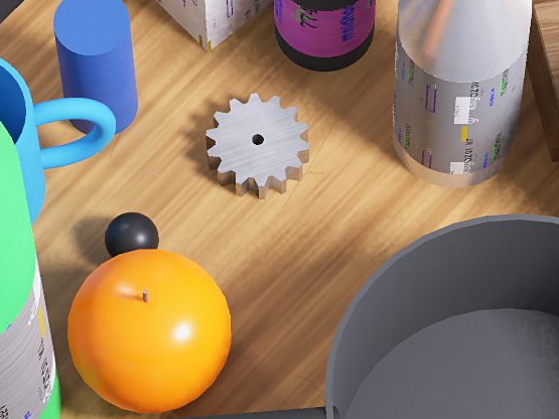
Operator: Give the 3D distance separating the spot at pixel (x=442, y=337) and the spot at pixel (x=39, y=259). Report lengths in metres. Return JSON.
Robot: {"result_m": 0.2}
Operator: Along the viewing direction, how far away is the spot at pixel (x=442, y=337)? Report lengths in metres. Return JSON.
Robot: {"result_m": 1.6}
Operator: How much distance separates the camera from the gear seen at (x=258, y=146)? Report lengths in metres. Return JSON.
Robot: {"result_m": 1.6}
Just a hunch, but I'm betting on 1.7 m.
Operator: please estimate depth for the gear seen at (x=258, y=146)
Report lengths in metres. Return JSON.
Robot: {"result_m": 1.6}
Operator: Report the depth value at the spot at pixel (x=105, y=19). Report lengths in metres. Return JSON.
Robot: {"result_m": 1.5}
